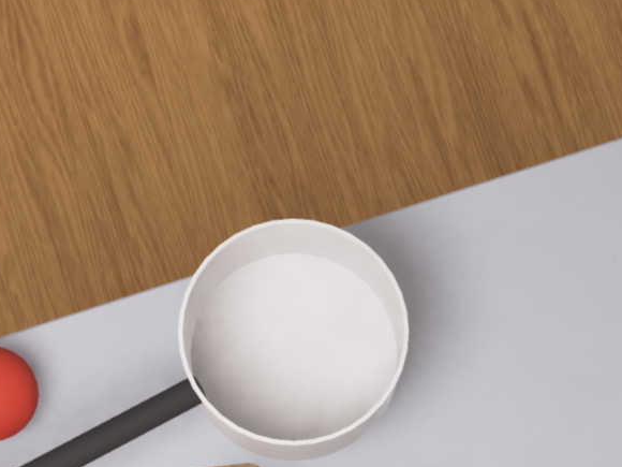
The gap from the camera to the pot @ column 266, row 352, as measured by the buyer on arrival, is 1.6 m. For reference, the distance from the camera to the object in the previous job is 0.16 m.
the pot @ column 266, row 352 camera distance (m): 1.6
